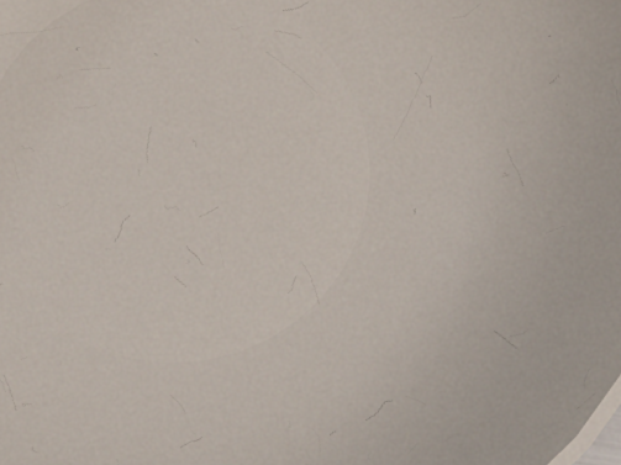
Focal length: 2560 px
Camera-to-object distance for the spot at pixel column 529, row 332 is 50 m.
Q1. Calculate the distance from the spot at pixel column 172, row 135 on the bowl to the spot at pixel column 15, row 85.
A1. About 3.4 cm.

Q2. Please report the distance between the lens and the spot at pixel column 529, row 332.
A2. About 50 cm, going by the photo. Is 50 m a typo?

